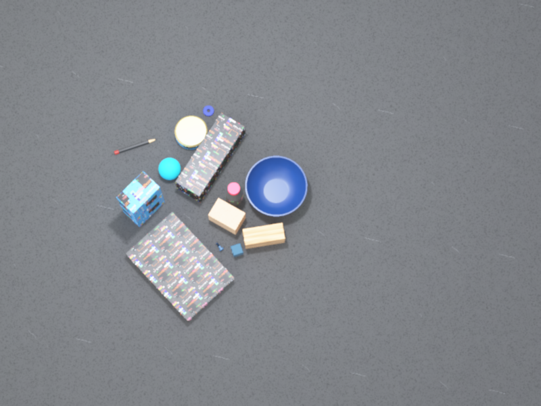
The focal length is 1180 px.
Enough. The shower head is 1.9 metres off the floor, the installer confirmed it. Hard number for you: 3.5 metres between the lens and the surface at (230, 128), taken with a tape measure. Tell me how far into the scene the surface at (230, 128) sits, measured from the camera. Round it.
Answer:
3.5 metres.
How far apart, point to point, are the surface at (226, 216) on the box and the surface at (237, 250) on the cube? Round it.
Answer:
0.1 metres.
